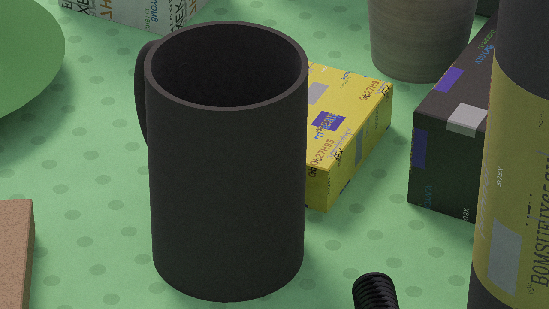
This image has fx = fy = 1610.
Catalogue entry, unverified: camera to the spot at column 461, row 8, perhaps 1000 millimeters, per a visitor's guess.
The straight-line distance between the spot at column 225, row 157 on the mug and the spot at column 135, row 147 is 157 millimeters.
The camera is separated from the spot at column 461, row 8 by 878 millimeters.
